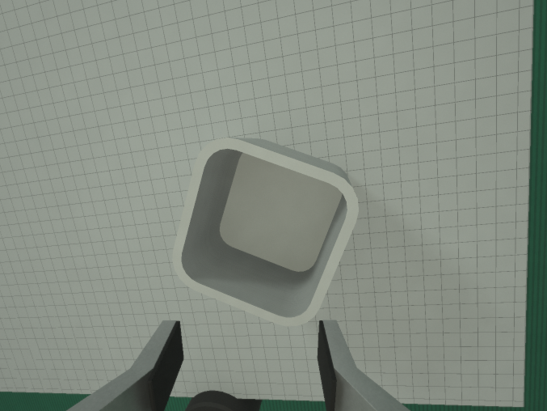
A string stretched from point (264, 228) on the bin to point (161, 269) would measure 14 centimetres.
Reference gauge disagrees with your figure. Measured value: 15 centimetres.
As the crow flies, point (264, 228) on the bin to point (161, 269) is 15 centimetres.
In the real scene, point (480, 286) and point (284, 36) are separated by 33 centimetres, point to point.
